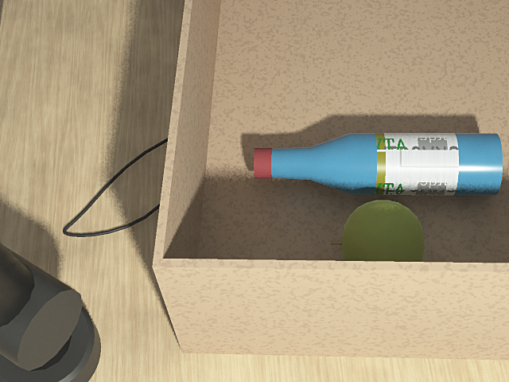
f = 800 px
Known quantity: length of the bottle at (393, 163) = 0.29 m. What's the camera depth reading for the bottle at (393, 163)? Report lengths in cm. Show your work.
Physical span ≈ 29.0 cm (your figure)
Edges: (254, 164), (502, 164)
Span in the image = 502 − 254 = 248 px
Distance from the camera = focal length × physical span ÷ span in the image = 800 × 29.0 ÷ 248 = 93.5 cm
